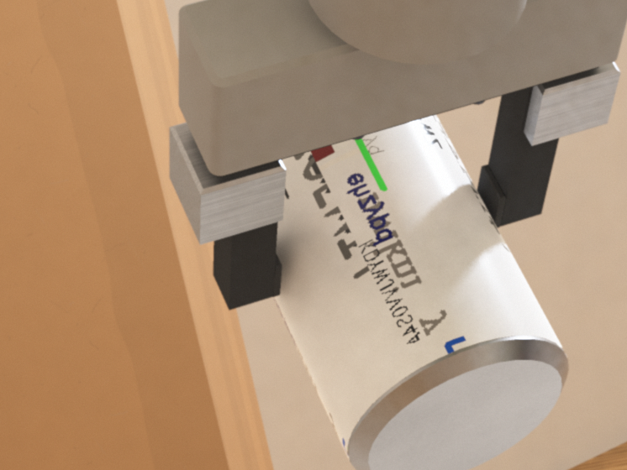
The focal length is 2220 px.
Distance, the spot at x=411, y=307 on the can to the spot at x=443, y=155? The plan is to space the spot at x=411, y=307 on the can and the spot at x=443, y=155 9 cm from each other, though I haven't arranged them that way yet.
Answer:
Straight-line distance, the spot at x=411, y=307 on the can to the spot at x=443, y=155: 6 cm.
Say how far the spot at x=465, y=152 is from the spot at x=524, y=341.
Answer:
The 3D distance between the spot at x=465, y=152 and the spot at x=524, y=341 comes to 253 cm.
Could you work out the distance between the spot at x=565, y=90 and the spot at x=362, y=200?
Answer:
The Euclidean distance from the spot at x=565, y=90 to the spot at x=362, y=200 measures 6 cm.
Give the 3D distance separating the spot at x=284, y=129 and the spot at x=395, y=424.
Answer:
The vector from the spot at x=284, y=129 to the spot at x=395, y=424 has a length of 9 cm.
